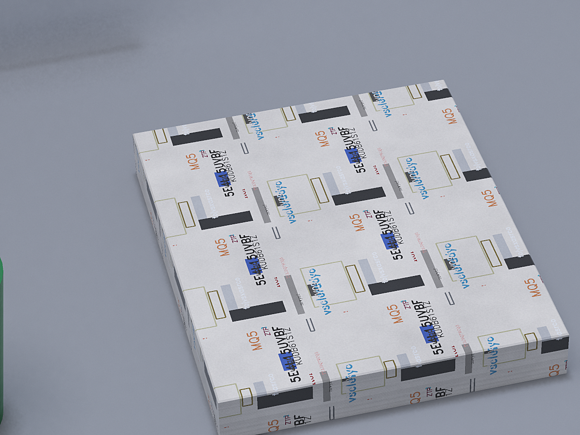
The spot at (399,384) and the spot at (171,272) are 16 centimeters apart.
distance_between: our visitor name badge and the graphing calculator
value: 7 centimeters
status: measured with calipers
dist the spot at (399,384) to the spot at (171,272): 16 centimeters
